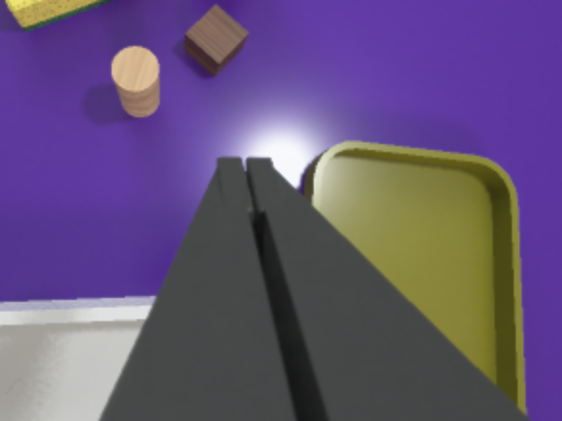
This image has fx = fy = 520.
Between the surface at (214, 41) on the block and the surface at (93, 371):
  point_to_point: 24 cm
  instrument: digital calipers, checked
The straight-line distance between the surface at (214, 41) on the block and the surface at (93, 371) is 24 cm.
